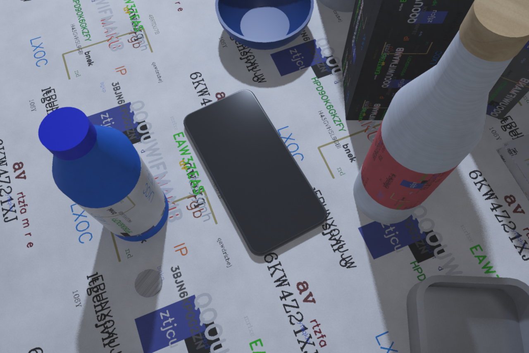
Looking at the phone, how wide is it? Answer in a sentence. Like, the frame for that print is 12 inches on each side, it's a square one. The true width of the phone is 3 inches.
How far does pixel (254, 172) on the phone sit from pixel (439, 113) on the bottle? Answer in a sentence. Between pixel (439, 113) on the bottle and pixel (254, 172) on the phone, the distance is 7.8 inches.
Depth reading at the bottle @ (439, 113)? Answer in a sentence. The camera sees the bottle @ (439, 113) at a depth of 9.8 inches.
